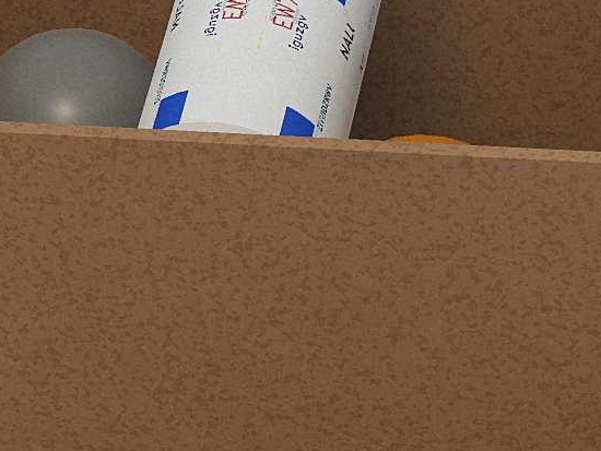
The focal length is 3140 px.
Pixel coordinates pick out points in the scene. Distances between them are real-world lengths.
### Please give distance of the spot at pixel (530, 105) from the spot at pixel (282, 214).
approx. 0.221 meters

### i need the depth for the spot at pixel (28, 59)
approx. 0.985 meters

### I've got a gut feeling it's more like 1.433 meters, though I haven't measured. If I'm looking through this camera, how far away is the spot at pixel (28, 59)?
approx. 0.985 meters

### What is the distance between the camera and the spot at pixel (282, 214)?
approx. 0.888 meters

